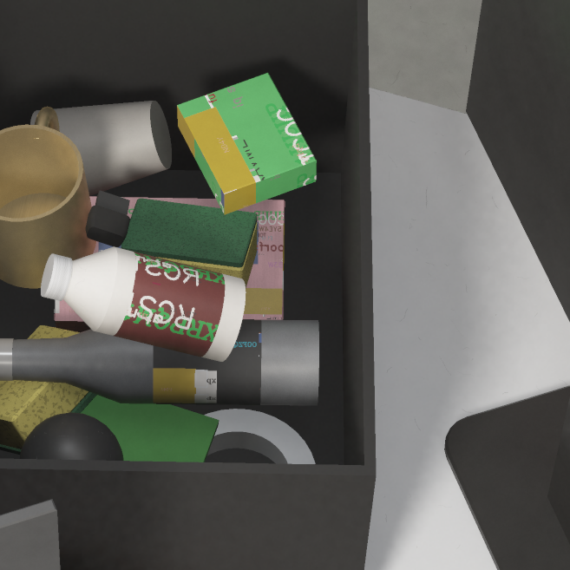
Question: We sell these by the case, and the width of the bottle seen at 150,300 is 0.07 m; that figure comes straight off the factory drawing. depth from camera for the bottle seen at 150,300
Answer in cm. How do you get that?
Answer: Actual size = 7.0 cm (from the question)
Opposite edges: (132, 340), (152, 257)
Apparent size = sqrt((152 - 132)^2 + (340 - 257)^2) = 85 px
Focal length ≈ 3090 px
Depth = focal length * actual size / apparent size = 3090 * 7.0 / 85 = 254.5 cm
